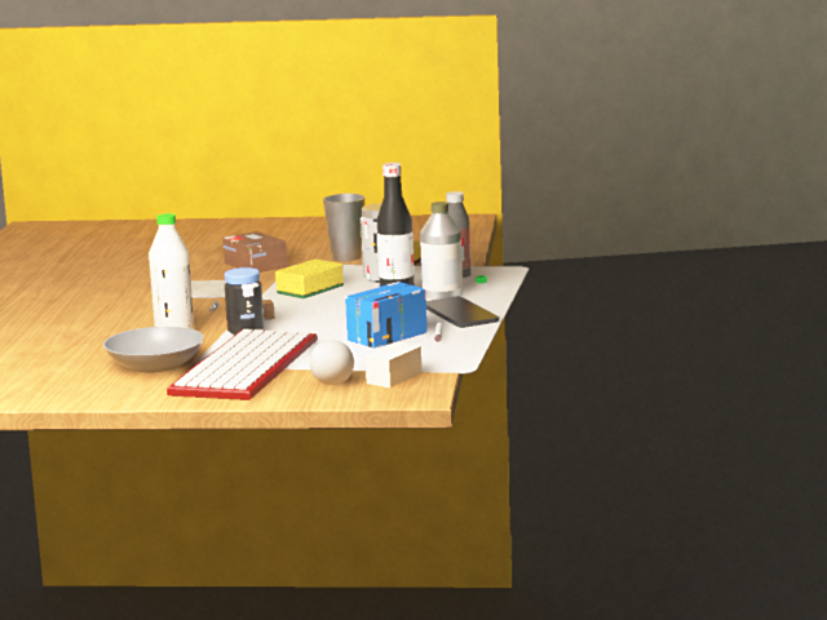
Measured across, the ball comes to 0.06 metres.
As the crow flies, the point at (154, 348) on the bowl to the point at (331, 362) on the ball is 0.35 metres.
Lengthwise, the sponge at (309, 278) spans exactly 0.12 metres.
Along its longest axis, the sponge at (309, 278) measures 0.12 metres.
